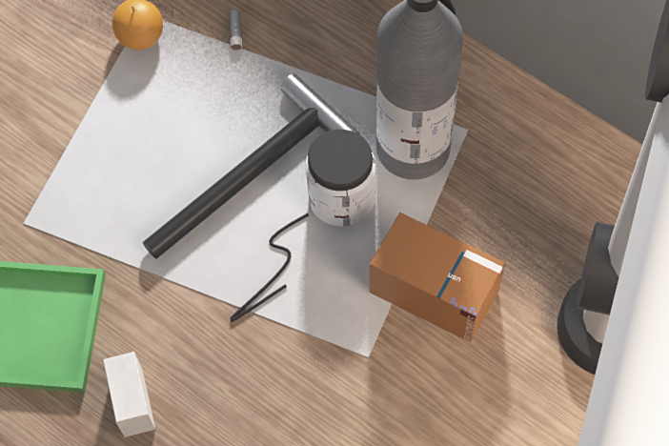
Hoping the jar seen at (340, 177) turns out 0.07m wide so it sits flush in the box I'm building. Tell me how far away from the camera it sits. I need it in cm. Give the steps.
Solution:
True span ~ 7.4 cm
Endpoints: (307, 177), (375, 177)
Span in pixels = 375 - 307 = 68 px
Focal length ~ 1330 px
Depth = focal length * true span / span in pixels = 1330 * 7.4 / 68 = 144.7 cm
